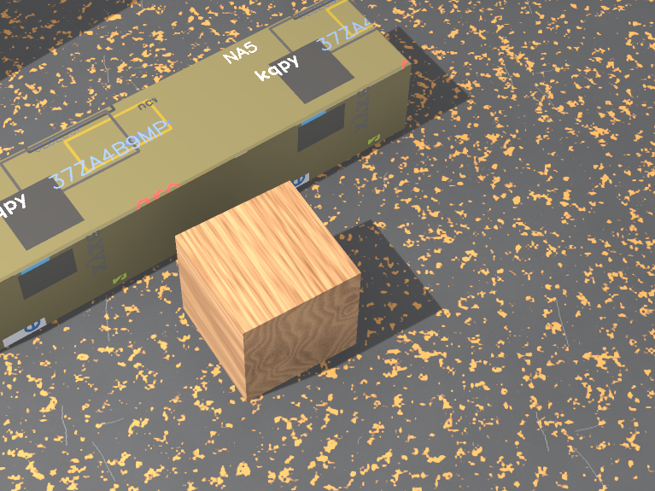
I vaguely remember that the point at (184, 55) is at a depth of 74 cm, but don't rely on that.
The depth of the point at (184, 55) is 58.3 cm.
